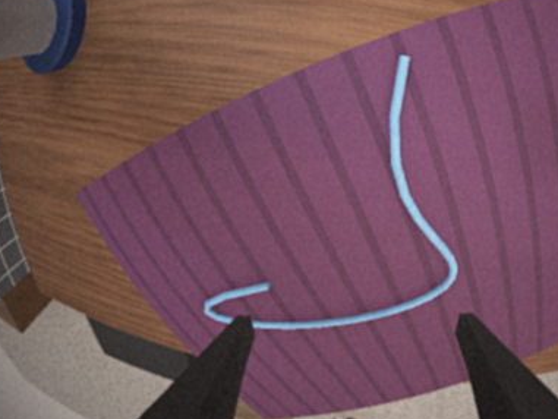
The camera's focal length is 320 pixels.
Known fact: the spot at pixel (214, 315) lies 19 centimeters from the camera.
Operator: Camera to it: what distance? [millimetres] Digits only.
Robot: 190
